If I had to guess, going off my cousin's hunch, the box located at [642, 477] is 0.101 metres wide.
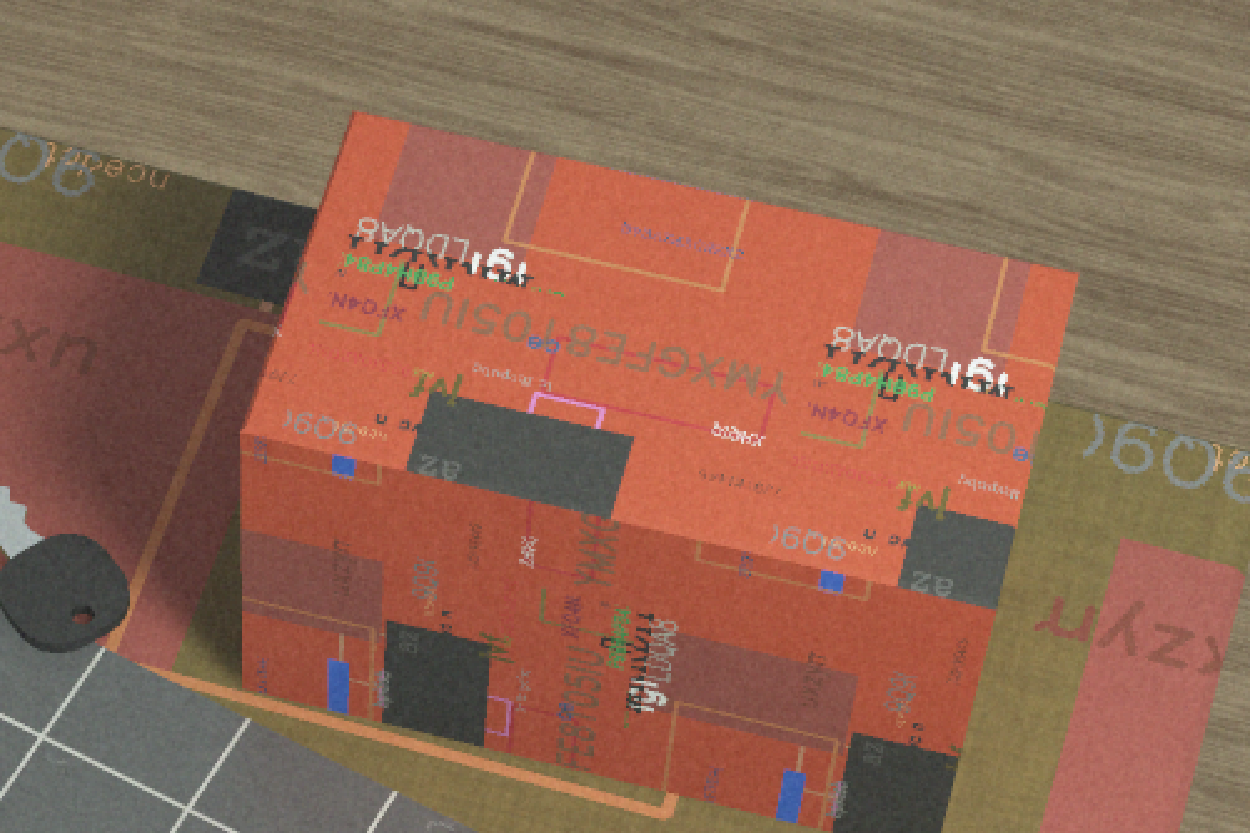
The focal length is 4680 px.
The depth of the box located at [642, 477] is 0.724 metres.
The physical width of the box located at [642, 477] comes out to 0.12 metres.
